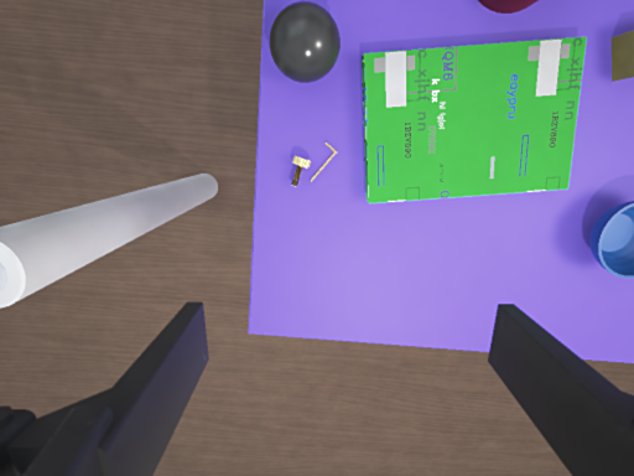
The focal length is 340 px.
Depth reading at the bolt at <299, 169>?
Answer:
About 37.3 cm
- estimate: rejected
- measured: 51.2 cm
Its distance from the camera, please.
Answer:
51.2 cm
